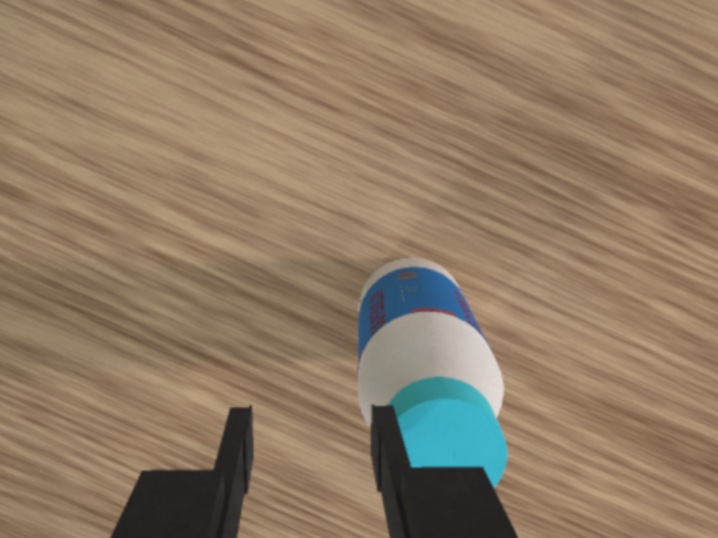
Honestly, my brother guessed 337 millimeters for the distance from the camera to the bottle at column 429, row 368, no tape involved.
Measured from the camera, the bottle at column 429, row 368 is 180 millimeters away.
